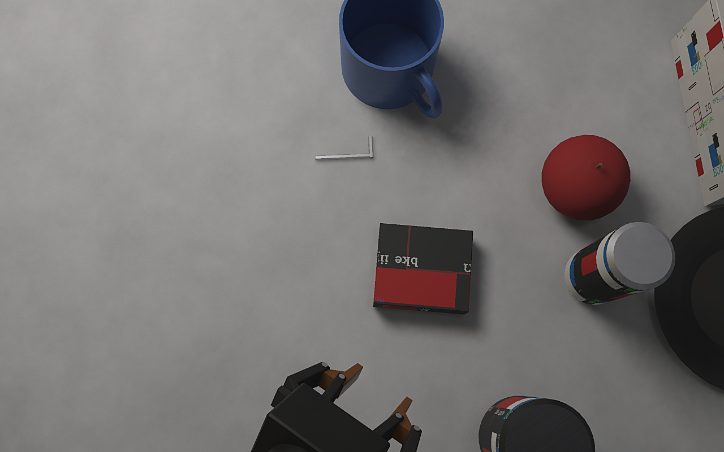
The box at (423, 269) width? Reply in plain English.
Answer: Just about 0.085 m.
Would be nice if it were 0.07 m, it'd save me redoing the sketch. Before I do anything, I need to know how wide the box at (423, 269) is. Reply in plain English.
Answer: 0.085 m
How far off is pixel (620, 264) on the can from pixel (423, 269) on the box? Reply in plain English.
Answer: ~0.177 m
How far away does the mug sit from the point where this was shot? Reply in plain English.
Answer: Depth: 0.768 m.
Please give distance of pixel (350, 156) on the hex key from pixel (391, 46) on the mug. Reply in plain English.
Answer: ~0.119 m
